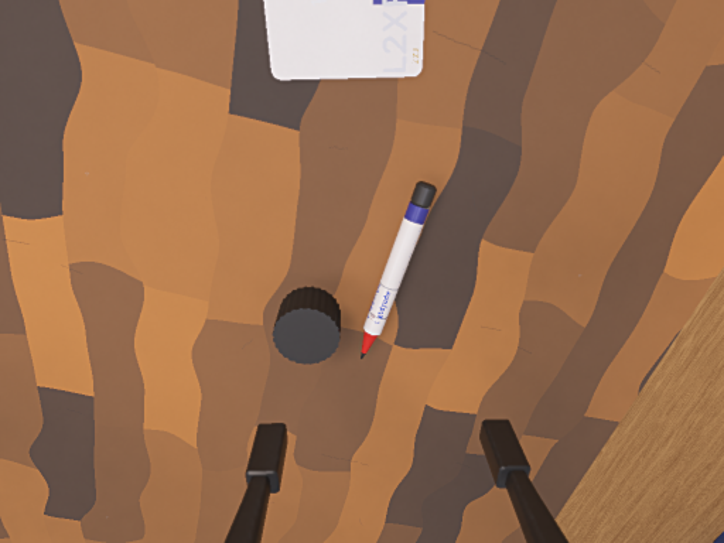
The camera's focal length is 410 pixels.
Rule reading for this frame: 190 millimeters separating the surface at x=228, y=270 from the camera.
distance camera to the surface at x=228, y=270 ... 190 millimeters
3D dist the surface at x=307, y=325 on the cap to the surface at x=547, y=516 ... 111 millimeters
